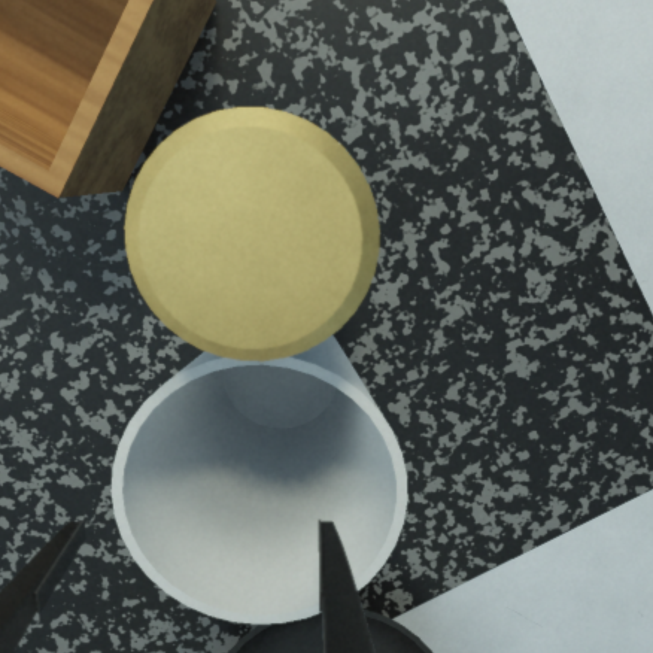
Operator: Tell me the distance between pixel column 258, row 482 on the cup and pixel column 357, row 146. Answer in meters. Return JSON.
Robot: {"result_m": 0.14}
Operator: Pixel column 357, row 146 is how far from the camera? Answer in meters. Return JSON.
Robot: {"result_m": 0.242}
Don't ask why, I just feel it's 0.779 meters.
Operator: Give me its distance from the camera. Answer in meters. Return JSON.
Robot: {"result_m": 0.242}
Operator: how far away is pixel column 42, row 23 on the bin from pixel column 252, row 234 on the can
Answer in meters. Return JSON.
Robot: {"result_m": 0.176}
